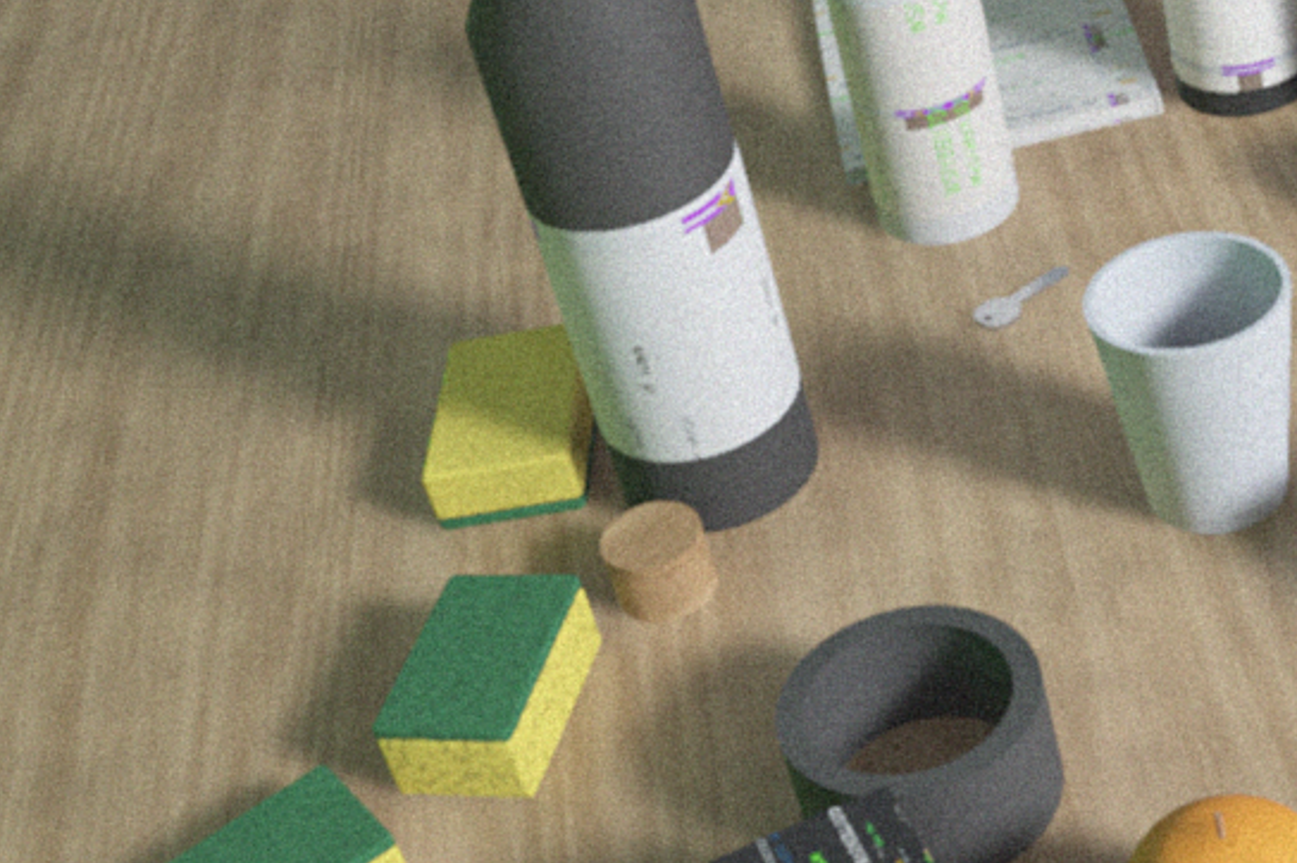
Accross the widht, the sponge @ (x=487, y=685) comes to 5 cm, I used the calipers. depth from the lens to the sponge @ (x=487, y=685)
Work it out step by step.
Physical span ~ 5.0 cm (as stated)
Opposite edges: (413, 651), (566, 718)
Apparent span = sqrt((566 - 413)**2 + (718 - 651)**2) = 167 px
Focal length ~ 2570 px
Depth = focal length * physical span / apparent span = 2570 * 5.0 / 167 = 76.9 cm
